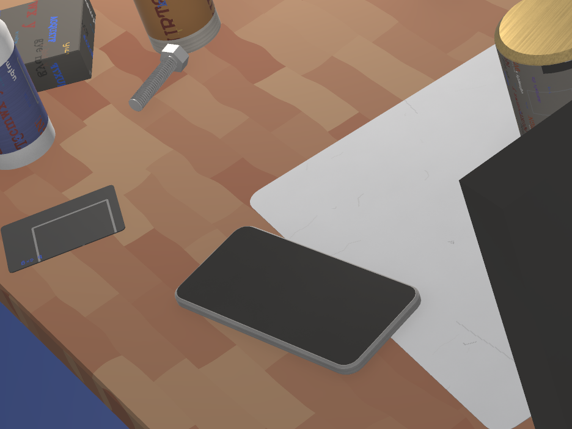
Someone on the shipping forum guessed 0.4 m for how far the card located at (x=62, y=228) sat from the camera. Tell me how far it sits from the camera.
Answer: 1.44 m or so.
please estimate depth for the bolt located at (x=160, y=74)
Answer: About 1.52 m from the camera.
